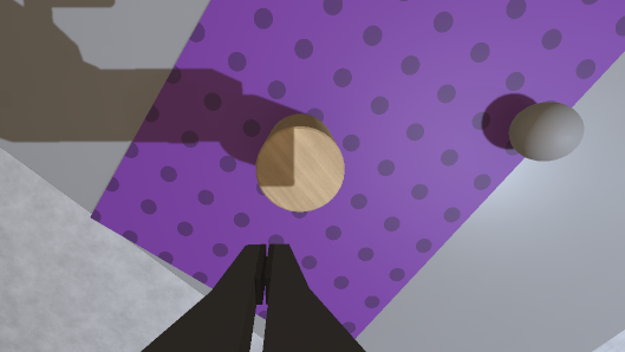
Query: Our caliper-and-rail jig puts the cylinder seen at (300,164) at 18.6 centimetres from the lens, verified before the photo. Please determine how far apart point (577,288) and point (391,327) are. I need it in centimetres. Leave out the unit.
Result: 17.2
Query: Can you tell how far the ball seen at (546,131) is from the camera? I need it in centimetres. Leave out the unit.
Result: 21.9
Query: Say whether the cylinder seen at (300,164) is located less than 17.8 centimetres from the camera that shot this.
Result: no
